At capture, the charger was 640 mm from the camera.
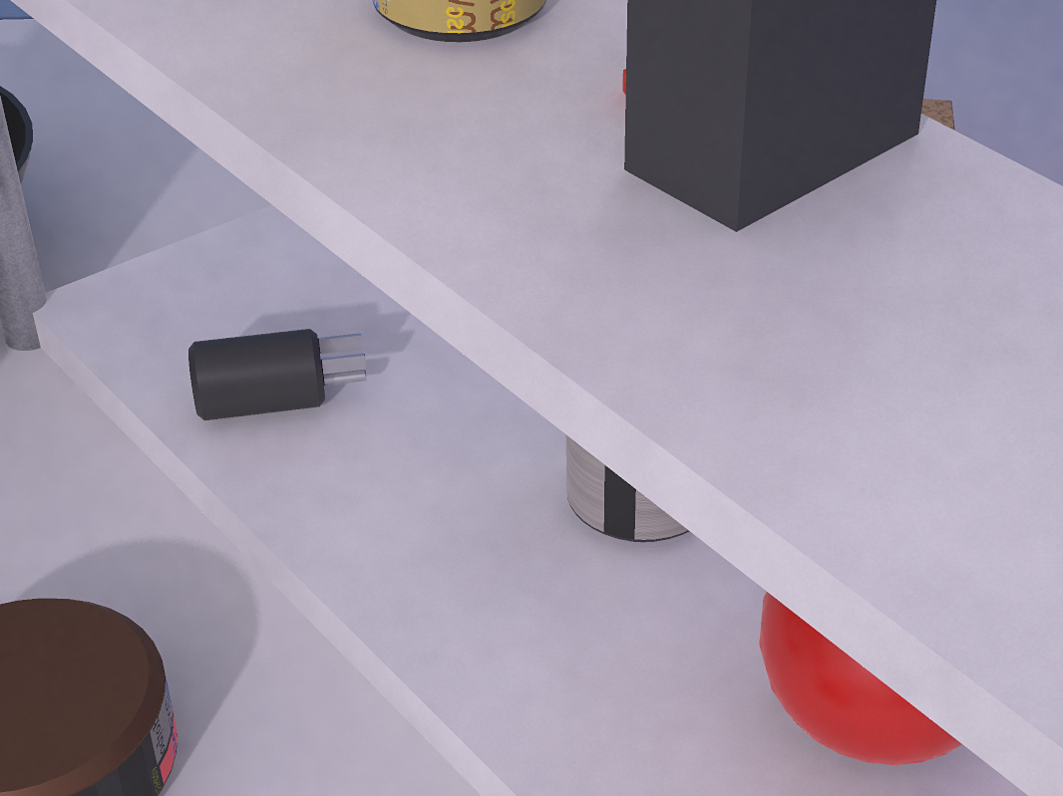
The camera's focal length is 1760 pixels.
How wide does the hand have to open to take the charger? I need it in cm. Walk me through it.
Distance ~ 64.0 cm (from the question)
Opposite edges: (273, 333), (282, 410)
Span in the image = sqrt((282 - 273)**2 + (410 - 333)**2) = 78 px
True span = distance * span in the image / focal length = 64.0 * 78 / 1760 = 2.8 cm
